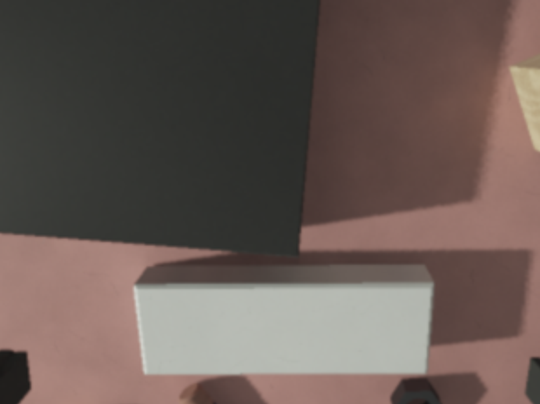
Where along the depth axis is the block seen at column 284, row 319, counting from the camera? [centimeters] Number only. 20.7
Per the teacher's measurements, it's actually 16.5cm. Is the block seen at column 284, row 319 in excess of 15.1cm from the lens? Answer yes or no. yes
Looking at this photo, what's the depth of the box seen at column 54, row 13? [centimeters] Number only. 13.6
